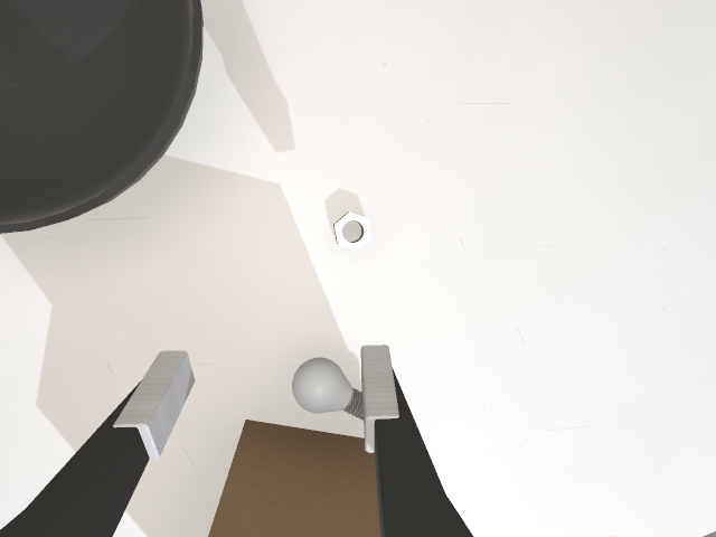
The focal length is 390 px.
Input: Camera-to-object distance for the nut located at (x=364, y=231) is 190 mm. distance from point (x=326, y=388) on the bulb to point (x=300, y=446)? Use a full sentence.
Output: Point (x=326, y=388) on the bulb and point (x=300, y=446) are 35 mm apart.
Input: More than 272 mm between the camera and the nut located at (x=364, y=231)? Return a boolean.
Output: False
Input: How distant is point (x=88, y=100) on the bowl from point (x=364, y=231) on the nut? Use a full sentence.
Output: In the real scene, point (x=364, y=231) on the nut and point (x=88, y=100) on the bowl are separated by 135 mm, point to point.
